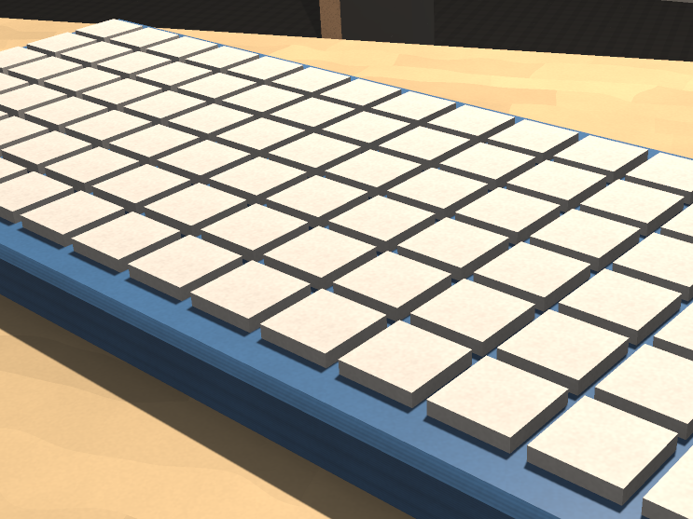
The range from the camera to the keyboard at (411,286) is 20.6 cm.
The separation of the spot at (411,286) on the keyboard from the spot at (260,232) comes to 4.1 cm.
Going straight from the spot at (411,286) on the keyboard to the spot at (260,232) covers 4.1 cm.
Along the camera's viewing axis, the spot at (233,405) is 20.2 cm out.
